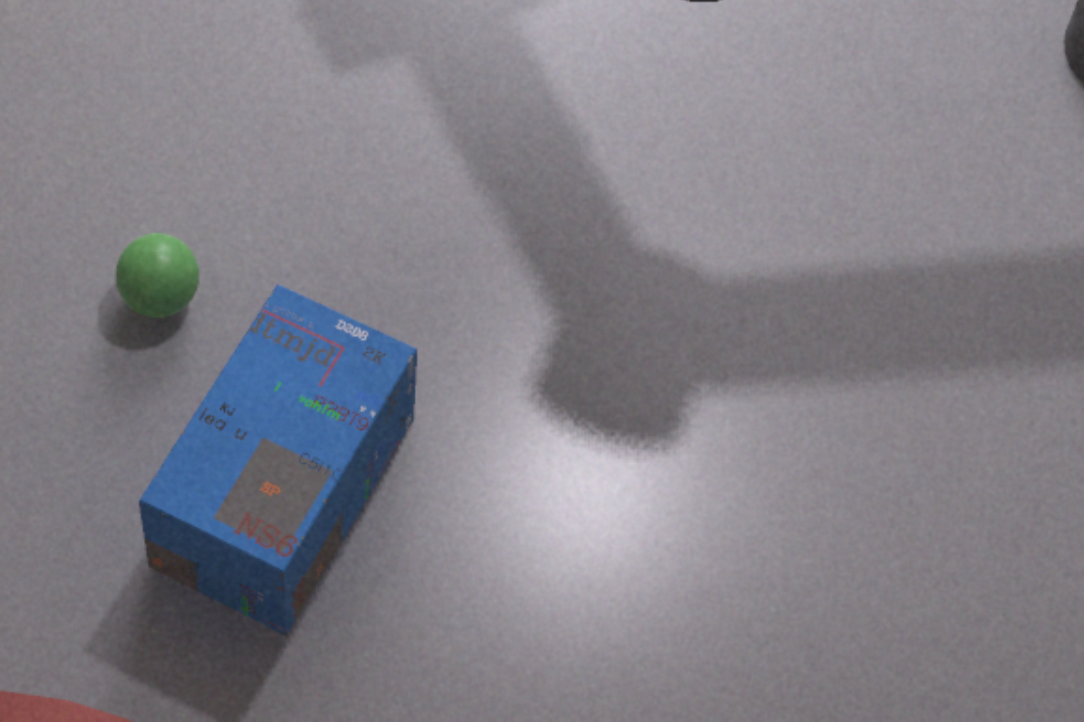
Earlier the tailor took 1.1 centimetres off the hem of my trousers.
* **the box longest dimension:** 13.9 centimetres
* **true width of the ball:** 3.9 centimetres
